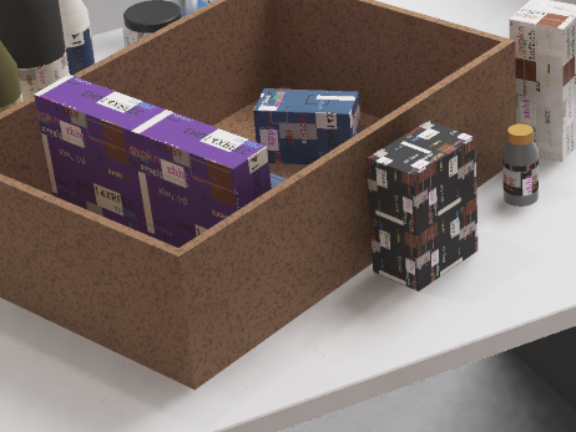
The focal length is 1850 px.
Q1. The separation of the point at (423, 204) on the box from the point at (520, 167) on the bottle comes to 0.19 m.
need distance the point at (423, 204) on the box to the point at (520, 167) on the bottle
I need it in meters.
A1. 0.19

